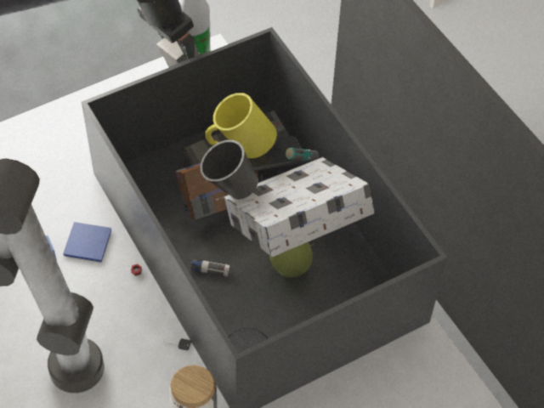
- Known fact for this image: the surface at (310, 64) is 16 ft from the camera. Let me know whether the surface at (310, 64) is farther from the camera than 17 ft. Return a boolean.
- false
